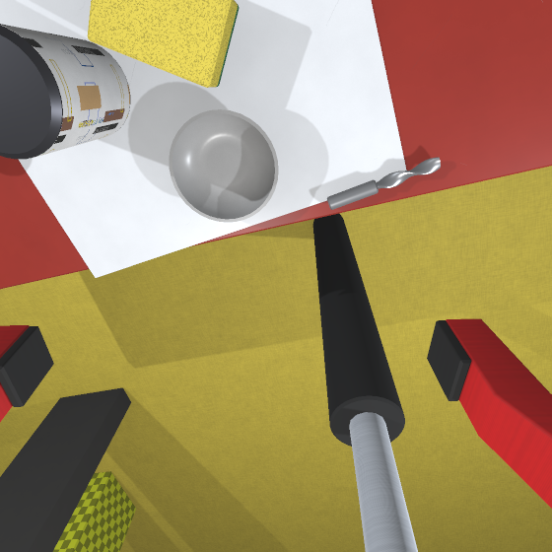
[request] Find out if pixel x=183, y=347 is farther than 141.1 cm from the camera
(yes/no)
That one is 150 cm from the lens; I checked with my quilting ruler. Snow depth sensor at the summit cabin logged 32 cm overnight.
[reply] Yes
